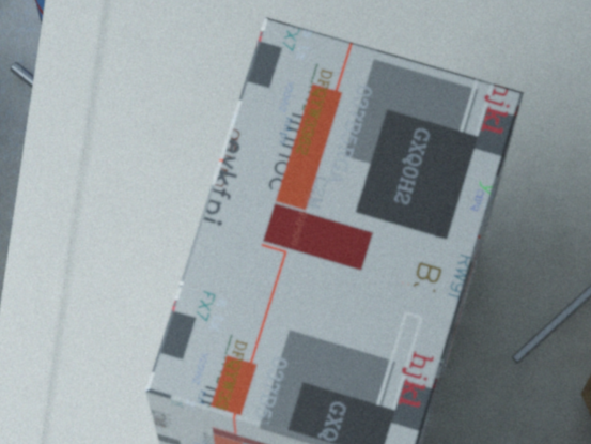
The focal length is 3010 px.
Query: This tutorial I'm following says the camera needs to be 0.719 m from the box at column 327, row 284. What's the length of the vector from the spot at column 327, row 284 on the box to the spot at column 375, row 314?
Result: Approx. 0.013 m.
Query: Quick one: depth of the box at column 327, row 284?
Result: Approx. 0.695 m.
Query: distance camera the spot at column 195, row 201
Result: Approx. 0.869 m.
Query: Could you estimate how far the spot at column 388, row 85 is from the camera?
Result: Approx. 0.706 m.
